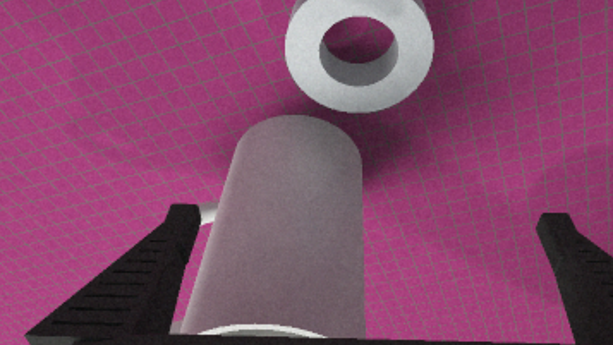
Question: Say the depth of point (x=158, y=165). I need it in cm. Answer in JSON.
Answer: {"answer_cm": 26.4}

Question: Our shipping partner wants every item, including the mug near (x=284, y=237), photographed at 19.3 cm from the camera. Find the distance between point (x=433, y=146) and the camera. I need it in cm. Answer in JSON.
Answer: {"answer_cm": 24}

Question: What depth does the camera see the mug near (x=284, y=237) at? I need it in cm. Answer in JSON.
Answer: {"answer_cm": 17.8}

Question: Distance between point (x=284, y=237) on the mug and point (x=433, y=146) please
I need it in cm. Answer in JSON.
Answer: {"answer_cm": 10.3}

